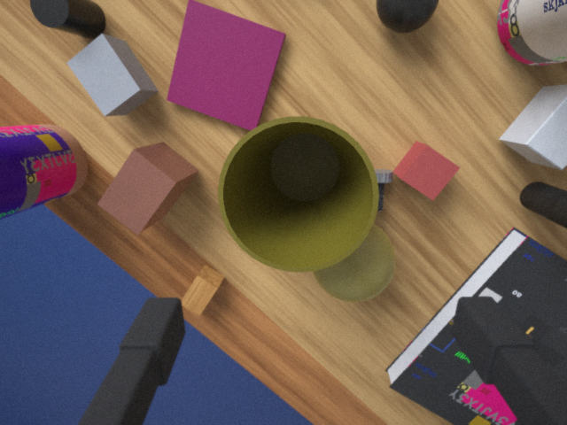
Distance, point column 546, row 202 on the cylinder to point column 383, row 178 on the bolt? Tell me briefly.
About 4.4 inches, straight-line.

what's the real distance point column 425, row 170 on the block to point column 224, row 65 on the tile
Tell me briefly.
About 6.7 inches, straight-line.

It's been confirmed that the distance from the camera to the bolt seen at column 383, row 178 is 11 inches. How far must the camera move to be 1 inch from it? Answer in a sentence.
It works out to 10 inches.

